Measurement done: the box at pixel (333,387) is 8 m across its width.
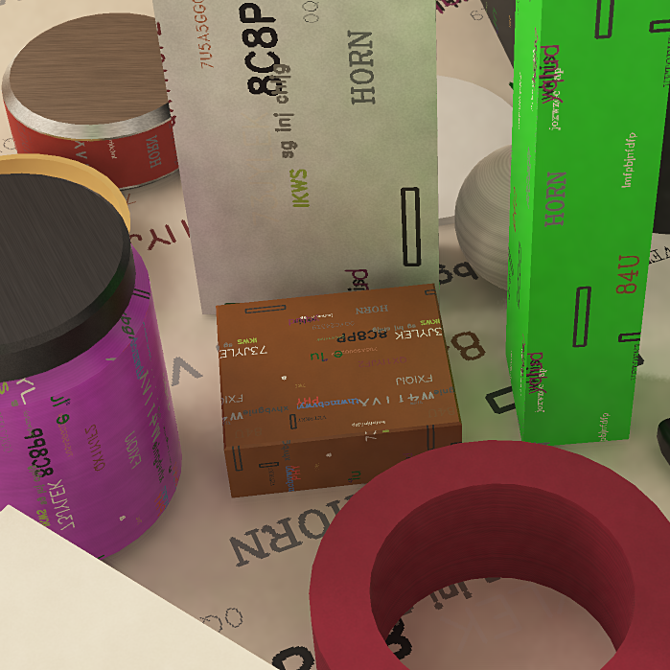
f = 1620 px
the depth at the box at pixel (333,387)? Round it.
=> 55 centimeters
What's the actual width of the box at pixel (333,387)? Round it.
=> That 8 m doesn't fit this picture. I'd estimate 8 centimeters.
